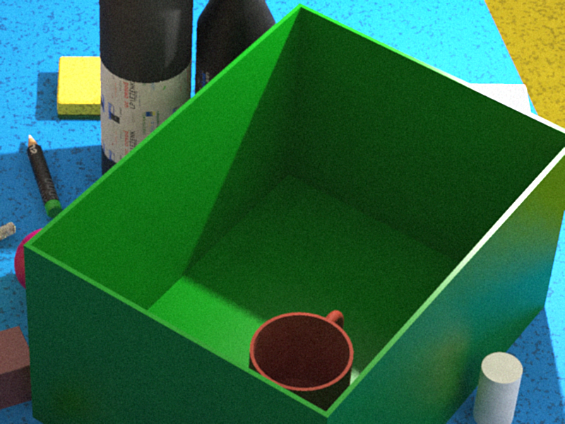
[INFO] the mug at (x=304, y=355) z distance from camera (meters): 1.84
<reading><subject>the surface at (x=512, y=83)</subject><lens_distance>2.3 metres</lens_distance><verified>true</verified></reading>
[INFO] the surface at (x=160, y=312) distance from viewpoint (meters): 2.02
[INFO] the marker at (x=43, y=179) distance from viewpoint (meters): 2.13
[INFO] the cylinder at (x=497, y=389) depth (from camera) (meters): 1.9
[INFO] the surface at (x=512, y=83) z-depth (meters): 2.3
